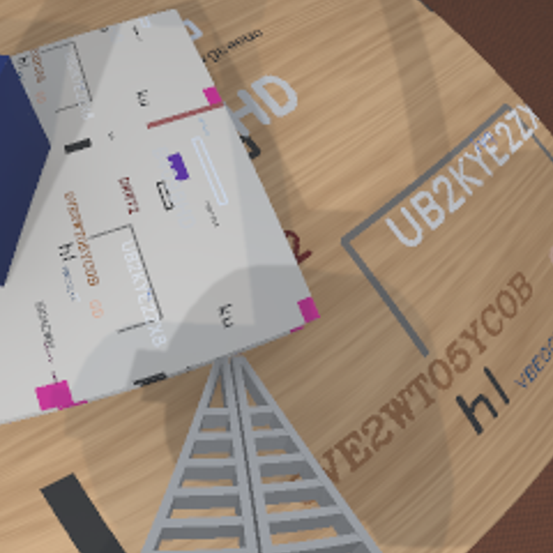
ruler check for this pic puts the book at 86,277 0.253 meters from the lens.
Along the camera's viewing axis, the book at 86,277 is 0.253 meters out.
